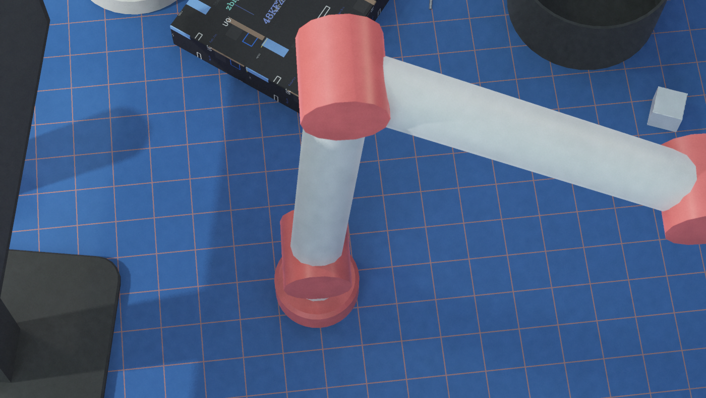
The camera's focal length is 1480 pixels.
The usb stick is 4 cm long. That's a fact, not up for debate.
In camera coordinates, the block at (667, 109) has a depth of 153 cm.
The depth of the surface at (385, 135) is 155 cm.
